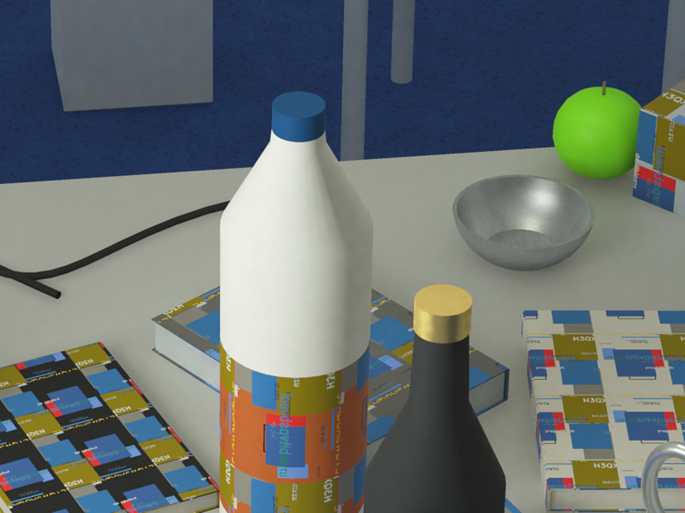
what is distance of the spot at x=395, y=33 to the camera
~4.35 metres
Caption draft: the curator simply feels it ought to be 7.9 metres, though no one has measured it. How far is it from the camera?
~4.35 metres
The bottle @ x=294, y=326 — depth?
~1.9 metres
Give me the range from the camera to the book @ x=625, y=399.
~2.15 metres
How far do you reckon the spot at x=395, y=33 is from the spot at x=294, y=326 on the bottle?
~2.48 metres
